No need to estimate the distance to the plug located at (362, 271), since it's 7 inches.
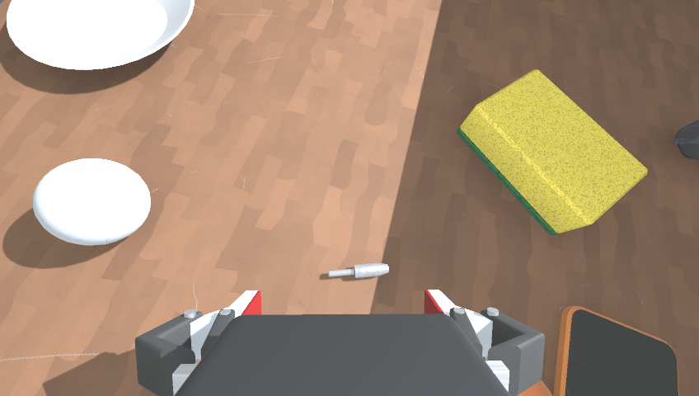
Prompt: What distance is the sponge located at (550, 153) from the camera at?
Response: 7 inches

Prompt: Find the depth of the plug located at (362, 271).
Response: 7 inches

